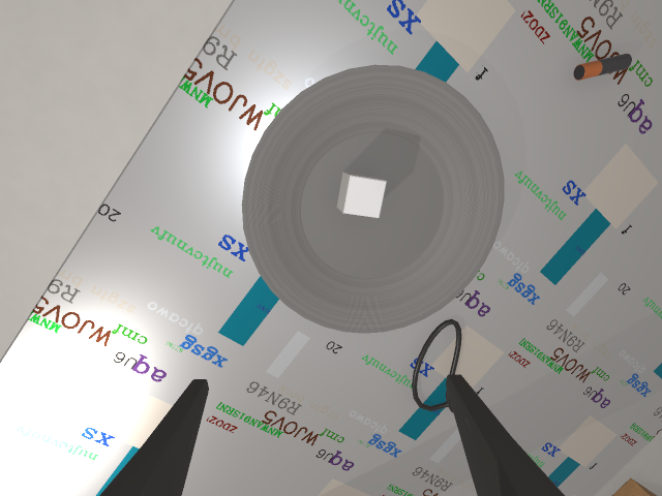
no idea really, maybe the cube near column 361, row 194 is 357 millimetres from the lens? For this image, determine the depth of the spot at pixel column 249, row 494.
~436 millimetres
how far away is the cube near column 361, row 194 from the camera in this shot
~310 millimetres
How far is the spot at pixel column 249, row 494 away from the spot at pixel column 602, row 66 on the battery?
~607 millimetres
